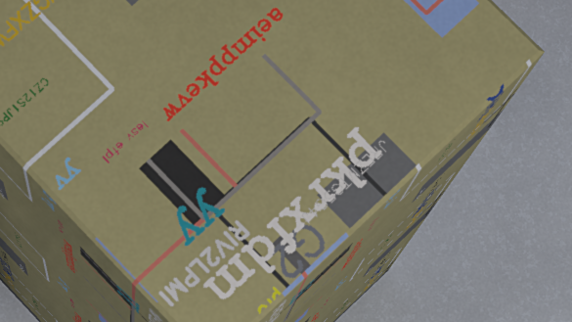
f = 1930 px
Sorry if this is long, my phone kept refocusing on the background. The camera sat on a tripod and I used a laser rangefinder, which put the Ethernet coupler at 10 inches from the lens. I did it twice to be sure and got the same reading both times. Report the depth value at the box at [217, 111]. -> 12.2 inches or so.
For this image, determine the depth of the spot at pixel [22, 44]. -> The spot at pixel [22, 44] sits about 12.2 inches away.
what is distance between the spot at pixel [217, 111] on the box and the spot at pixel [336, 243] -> 1.1 inches
